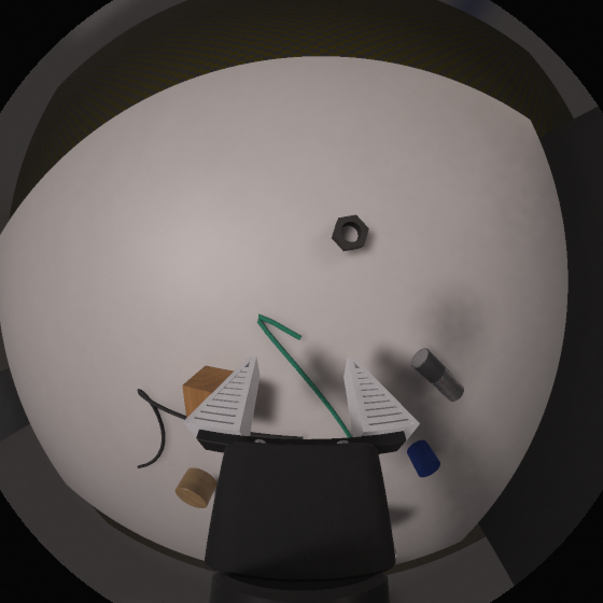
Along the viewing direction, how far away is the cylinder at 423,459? 165 mm
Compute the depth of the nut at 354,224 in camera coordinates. 166 mm
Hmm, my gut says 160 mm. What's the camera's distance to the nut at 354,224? 166 mm
